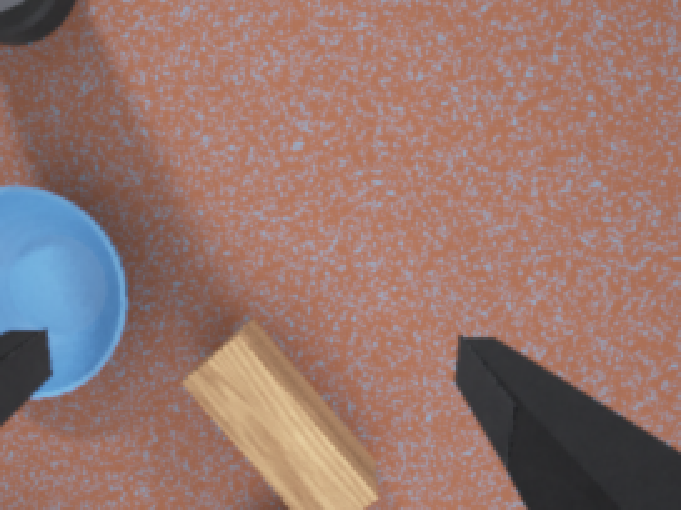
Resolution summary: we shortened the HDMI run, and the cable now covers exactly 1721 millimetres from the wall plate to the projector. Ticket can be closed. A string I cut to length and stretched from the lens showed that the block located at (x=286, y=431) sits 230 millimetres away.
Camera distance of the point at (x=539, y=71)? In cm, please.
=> 24.8 centimeters.
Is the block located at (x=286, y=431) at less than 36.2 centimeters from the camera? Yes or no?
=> Yes.
